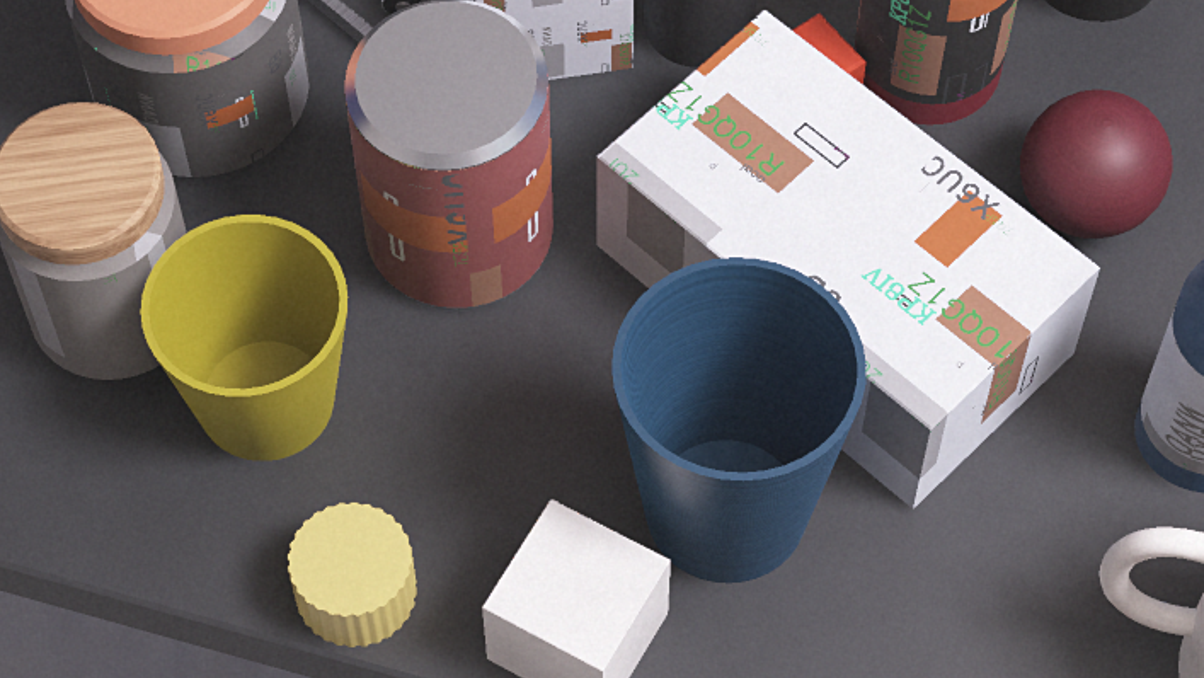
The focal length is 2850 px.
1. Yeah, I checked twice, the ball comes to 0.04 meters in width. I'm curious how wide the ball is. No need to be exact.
0.04 meters
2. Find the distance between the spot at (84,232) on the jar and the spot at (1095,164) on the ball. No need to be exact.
0.27 meters
